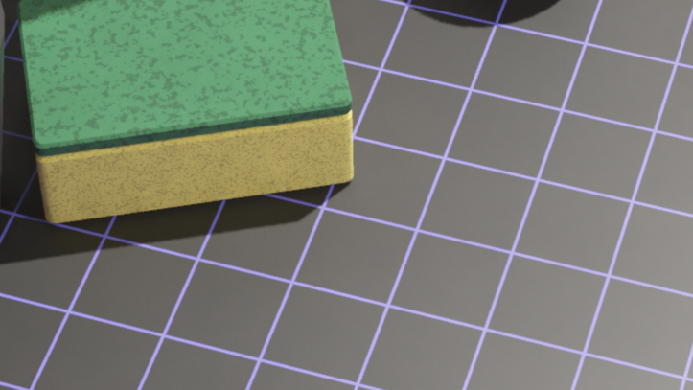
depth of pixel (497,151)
About 0.86 metres.
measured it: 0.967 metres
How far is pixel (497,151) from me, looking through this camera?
0.967 metres.
